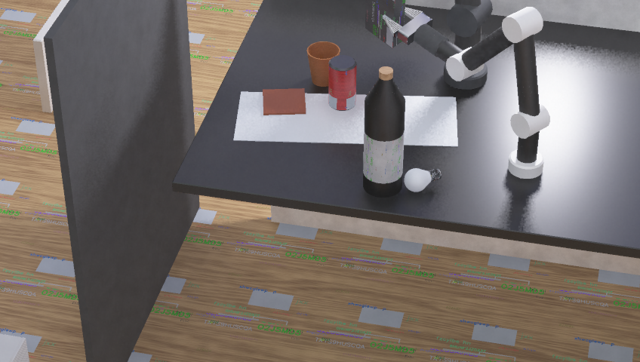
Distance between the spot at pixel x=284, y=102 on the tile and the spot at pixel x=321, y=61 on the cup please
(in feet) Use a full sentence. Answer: Measured in 3D, the distance from the spot at pixel x=284, y=102 on the tile to the spot at pixel x=321, y=61 on the cup is 0.4 ft.
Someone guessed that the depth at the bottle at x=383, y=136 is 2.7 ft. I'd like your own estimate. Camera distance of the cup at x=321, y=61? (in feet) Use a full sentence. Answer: Seen from the camera, the cup at x=321, y=61 lies at a depth of 12.1 ft.
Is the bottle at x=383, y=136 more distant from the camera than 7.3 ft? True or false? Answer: true
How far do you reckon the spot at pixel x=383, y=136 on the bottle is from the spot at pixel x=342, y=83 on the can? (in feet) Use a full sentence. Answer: A string stretched from the spot at pixel x=383, y=136 on the bottle to the spot at pixel x=342, y=83 on the can would measure 1.1 ft.
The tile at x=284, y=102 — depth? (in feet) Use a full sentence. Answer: The distance between the lens and the tile at x=284, y=102 is 12.1 ft.
